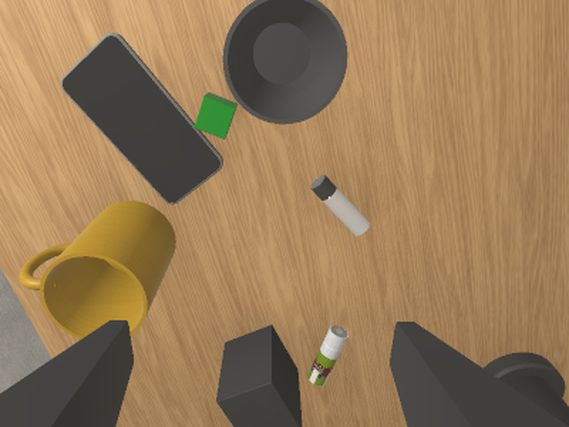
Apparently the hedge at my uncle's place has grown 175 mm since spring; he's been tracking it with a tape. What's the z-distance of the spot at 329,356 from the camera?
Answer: The spot at 329,356 sits 457 mm from the camera.
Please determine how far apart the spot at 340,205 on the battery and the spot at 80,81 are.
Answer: The spot at 340,205 on the battery and the spot at 80,81 are 251 mm apart.
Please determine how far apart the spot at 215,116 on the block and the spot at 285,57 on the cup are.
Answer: A straight line from the spot at 215,116 on the block to the spot at 285,57 on the cup would be 75 mm long.
